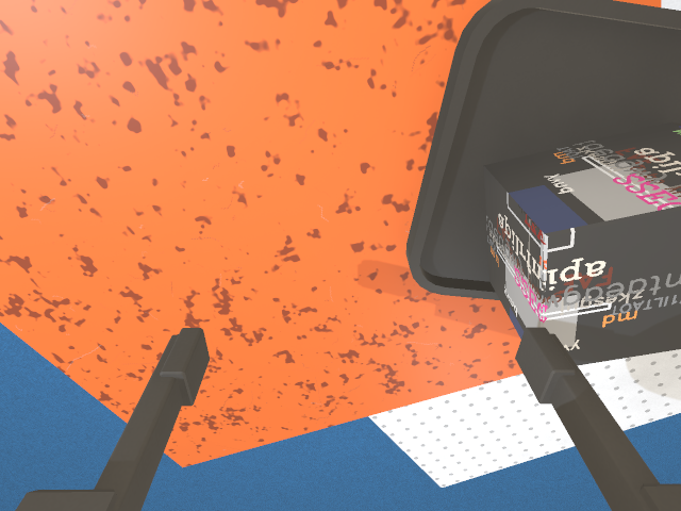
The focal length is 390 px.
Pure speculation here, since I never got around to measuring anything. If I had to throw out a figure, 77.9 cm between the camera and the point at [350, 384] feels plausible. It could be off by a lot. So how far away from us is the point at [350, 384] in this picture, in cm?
23.2

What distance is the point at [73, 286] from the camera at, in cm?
19.2

